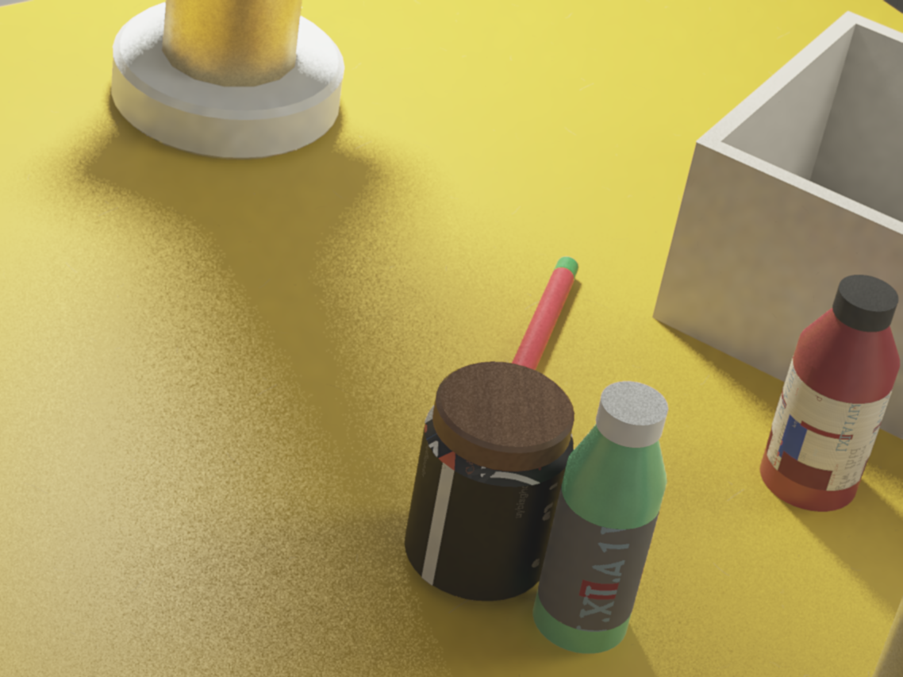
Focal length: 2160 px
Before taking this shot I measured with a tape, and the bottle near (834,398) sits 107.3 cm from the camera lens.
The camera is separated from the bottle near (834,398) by 107.3 cm.
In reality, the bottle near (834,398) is 5.1 cm wide.
